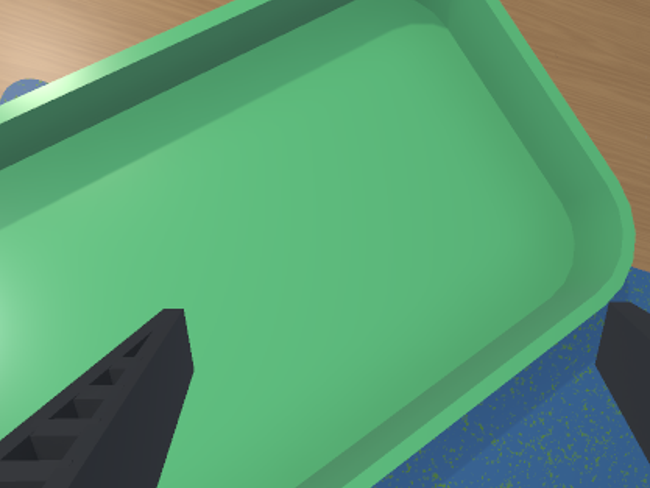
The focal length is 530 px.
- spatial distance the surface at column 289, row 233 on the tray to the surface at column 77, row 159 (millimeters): 100
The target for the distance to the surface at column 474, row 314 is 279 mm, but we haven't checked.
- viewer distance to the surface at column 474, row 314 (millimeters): 262
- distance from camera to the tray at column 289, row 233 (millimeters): 252
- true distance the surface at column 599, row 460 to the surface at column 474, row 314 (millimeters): 97
